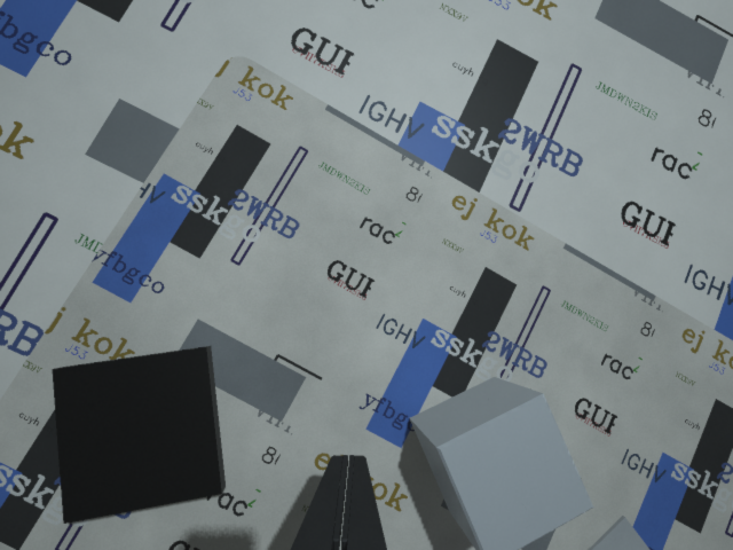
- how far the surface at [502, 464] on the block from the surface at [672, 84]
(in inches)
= 10.6
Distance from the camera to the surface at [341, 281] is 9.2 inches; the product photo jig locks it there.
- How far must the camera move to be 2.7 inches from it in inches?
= 6.5
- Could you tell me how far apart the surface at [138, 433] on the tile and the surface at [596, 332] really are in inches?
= 10.2
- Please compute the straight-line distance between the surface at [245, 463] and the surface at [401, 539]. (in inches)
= 3.7
